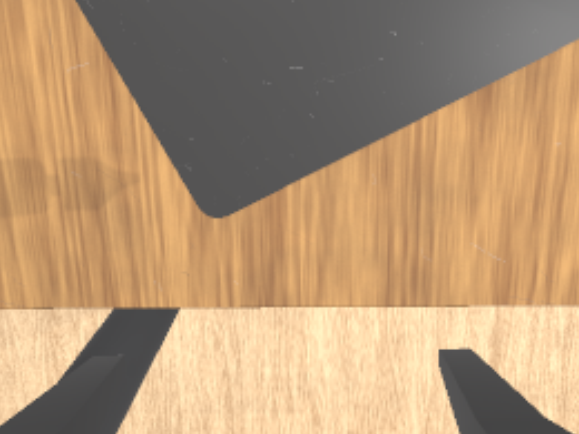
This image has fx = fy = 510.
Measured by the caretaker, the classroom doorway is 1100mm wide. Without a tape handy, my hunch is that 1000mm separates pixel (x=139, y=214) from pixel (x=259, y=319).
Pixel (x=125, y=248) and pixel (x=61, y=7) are 152mm apart.
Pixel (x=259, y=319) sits 1097mm from the camera.
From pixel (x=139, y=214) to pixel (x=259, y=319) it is 792mm.
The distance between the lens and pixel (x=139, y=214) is 334mm.
